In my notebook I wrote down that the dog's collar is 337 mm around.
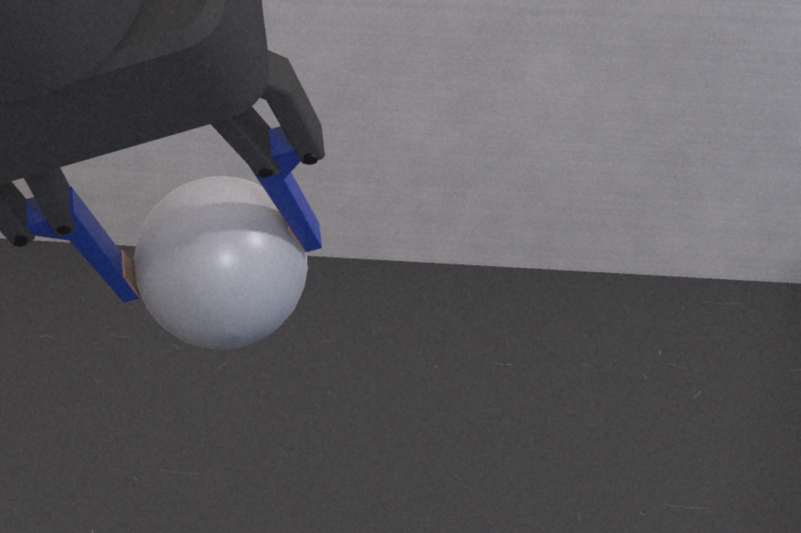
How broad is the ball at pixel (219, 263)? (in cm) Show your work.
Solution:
Depth ≈ 115.2 cm
Endpoints: (148, 310), (284, 220)
Size in the image = √((284 − 148)² + (310 − 220)²) = 163 px
Focal length ≈ 3560 px
True size = depth × size in the image ÷ focal length = 115.2 × 163 ÷ 3560 = 5.3 cm
